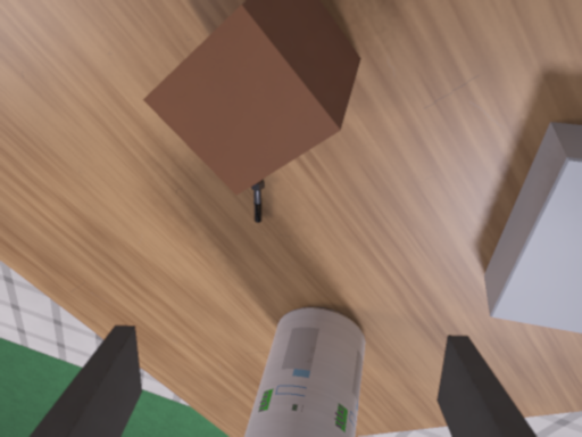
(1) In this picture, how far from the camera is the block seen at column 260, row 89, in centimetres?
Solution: Roughly 11.8 cm
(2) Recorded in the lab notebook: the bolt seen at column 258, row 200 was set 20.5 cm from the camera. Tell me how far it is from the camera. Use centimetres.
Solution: 20.5 cm
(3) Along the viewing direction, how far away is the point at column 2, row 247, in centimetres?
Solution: Roughly 28.3 cm
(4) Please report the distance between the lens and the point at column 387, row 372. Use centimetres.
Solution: Roughly 27.6 cm
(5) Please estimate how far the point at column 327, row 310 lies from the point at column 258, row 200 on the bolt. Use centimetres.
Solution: Roughly 7.9 cm
